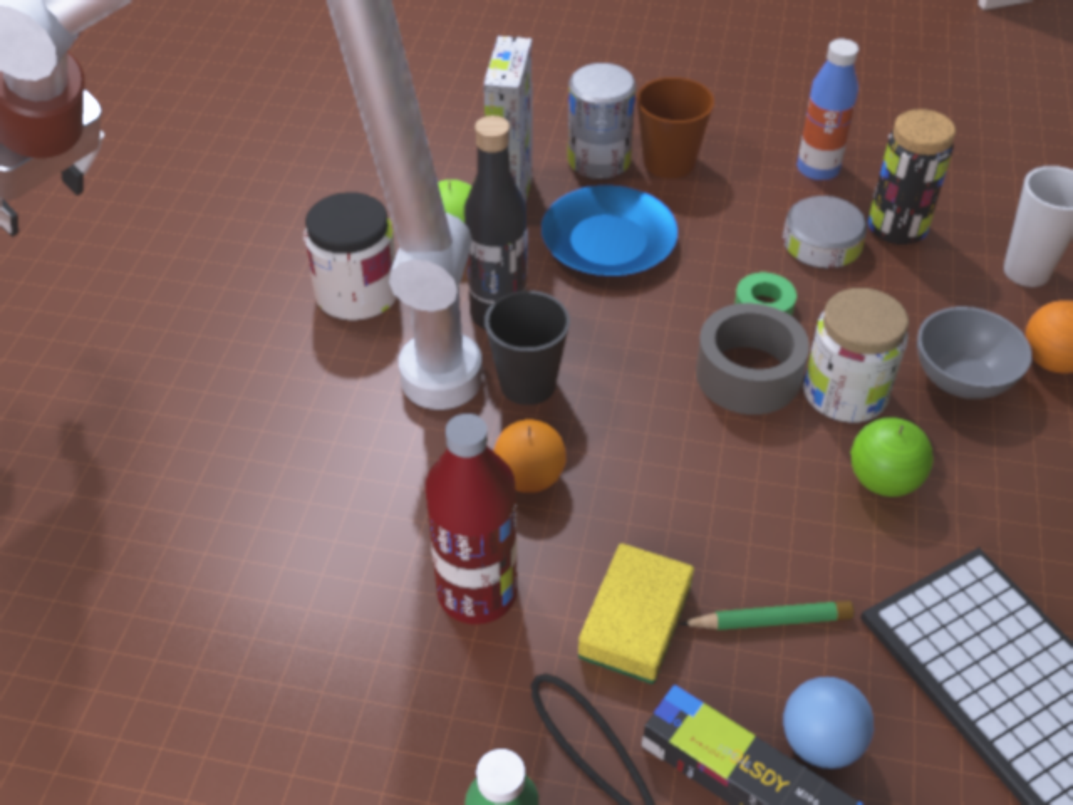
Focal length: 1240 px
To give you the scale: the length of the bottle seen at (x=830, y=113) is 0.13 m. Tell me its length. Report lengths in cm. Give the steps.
Actual span = 13.0 cm (from the question)
So the length is 13.0 cm.
